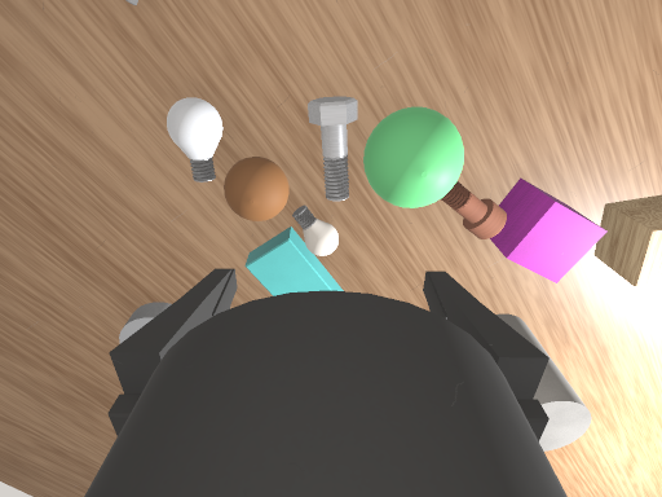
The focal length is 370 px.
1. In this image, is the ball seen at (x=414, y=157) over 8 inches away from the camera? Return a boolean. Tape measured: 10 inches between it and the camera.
true
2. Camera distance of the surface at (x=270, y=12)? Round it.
around 11 inches
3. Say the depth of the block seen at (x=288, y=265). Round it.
around 14 inches
